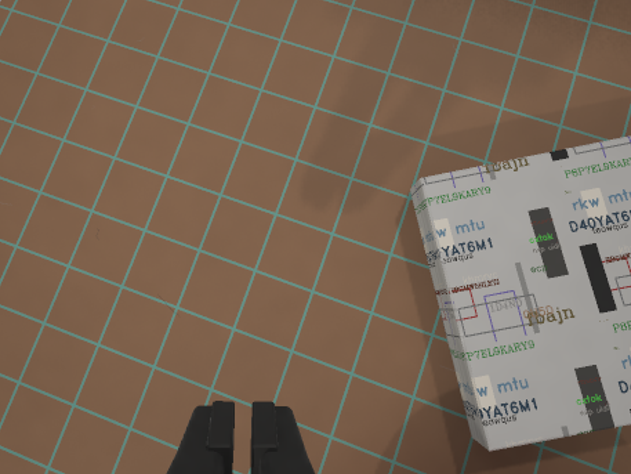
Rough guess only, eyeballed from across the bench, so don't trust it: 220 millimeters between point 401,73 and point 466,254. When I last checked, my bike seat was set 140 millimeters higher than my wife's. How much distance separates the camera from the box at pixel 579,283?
206 millimeters or so.
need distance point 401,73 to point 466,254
Estimated: 89 millimeters.
